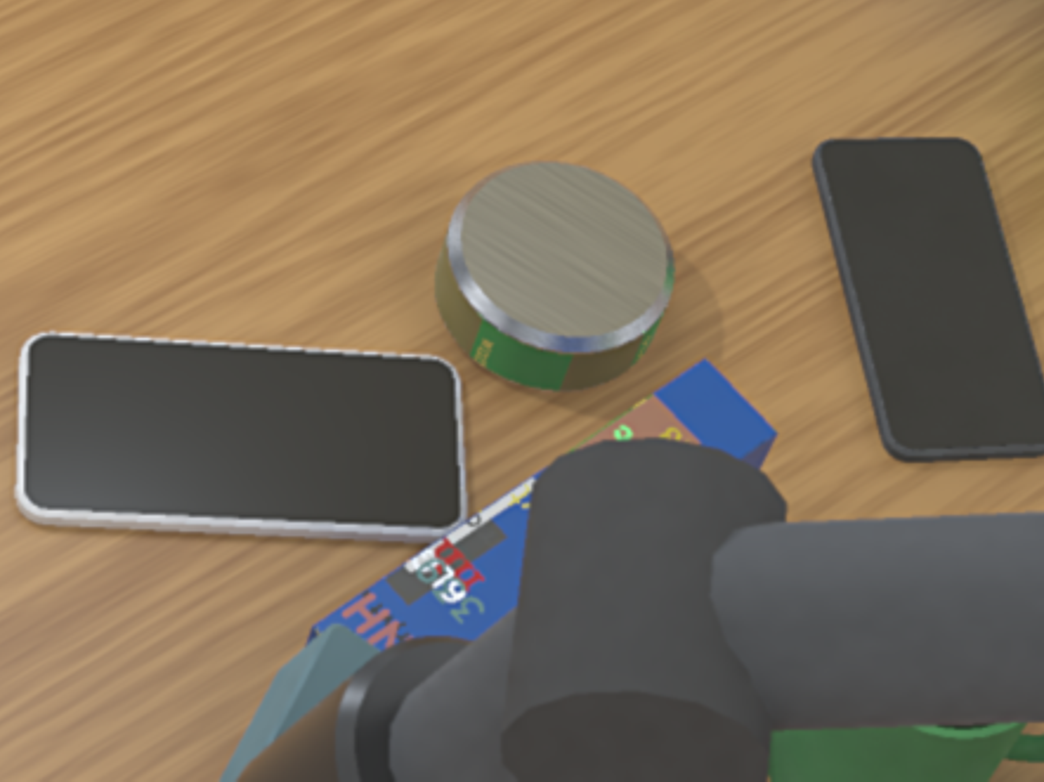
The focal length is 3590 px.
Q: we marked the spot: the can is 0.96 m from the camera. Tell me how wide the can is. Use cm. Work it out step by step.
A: Depth = 96.0 cm (from the question)
Edge pixels: (444, 239), (661, 312)
Size in the image = √((661 − 444)² + (312 − 239)²) = 229 px
True size = depth × size in the image ÷ focal length = 96.0 × 229 ÷ 3590 = 6.1 cm
